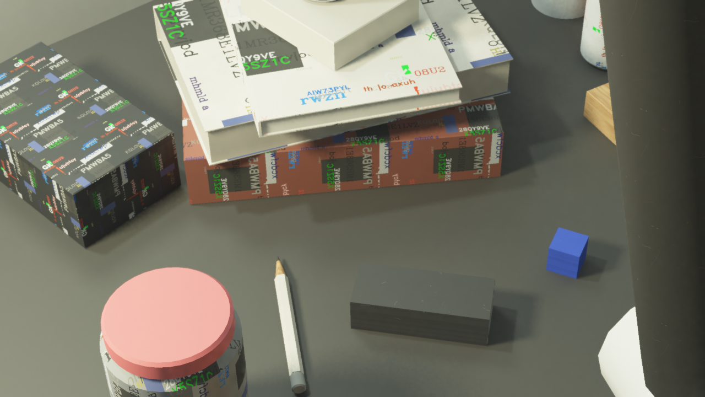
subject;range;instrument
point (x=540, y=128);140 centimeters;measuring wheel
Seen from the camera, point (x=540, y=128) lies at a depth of 140 centimeters.
